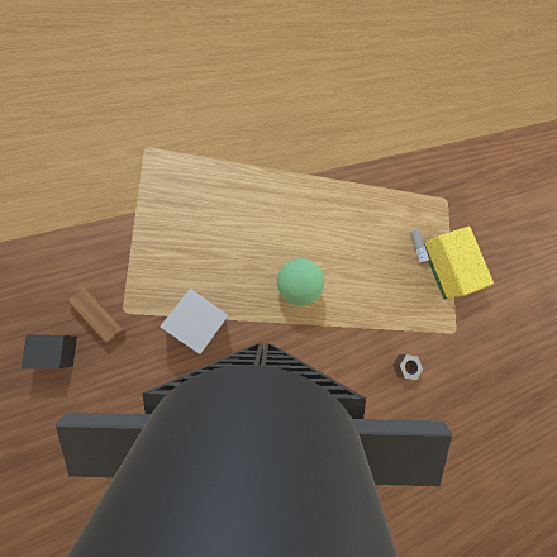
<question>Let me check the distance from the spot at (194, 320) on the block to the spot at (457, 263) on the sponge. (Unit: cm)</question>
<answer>37.8 centimeters</answer>
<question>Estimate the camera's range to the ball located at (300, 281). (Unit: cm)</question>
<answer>35.9 centimeters</answer>
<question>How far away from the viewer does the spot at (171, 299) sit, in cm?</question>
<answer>37.6 centimeters</answer>
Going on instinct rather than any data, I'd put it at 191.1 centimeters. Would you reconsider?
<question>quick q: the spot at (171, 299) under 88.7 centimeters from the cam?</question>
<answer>yep</answer>
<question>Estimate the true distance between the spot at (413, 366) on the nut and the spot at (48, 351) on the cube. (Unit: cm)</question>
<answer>45.1 centimeters</answer>
